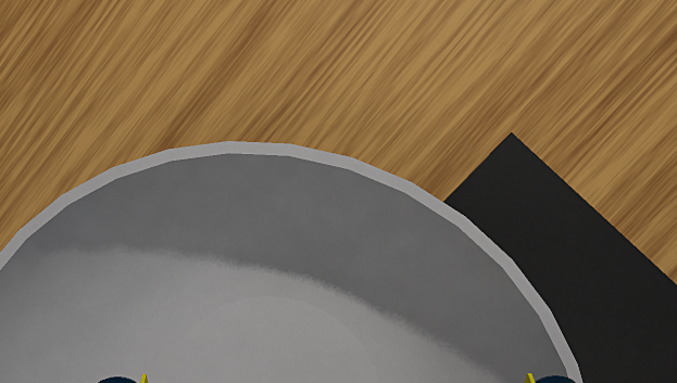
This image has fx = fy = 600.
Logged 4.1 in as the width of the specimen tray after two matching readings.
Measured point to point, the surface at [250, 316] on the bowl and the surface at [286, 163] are 2.6 in apart.
